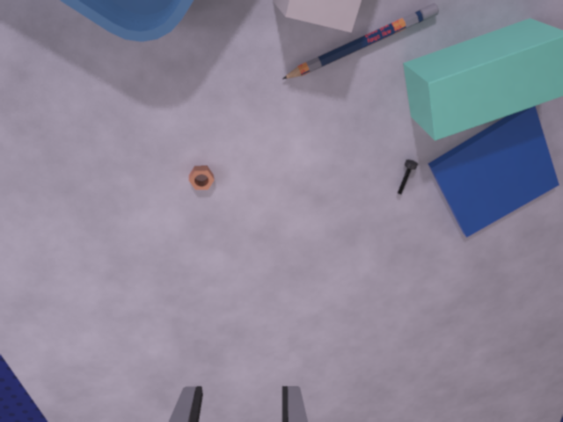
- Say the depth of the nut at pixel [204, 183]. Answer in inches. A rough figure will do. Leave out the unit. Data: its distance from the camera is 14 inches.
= 14
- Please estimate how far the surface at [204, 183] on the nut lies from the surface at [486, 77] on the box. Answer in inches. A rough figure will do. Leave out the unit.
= 8
